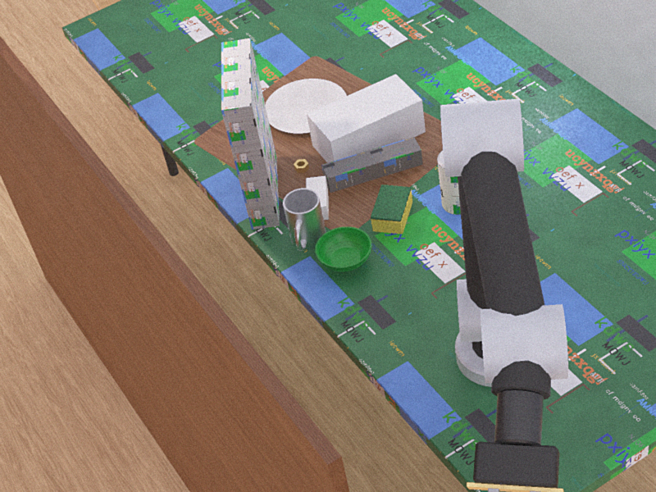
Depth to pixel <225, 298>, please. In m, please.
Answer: 3.3 metres from the camera.
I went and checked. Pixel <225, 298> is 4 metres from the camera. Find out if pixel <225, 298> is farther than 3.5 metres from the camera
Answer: yep
